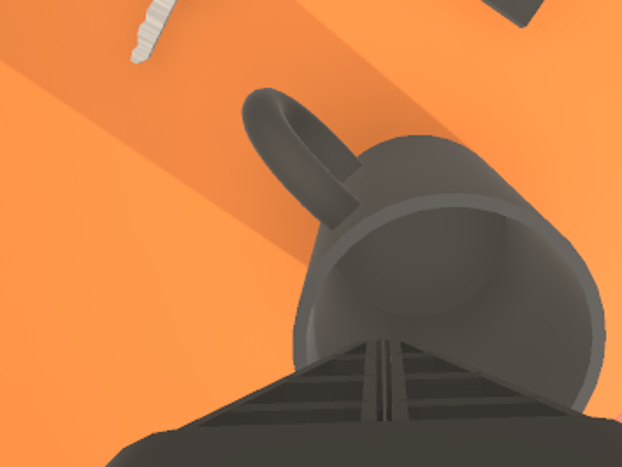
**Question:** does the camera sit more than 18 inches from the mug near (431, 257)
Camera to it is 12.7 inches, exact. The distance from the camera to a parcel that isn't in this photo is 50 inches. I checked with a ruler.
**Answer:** No.

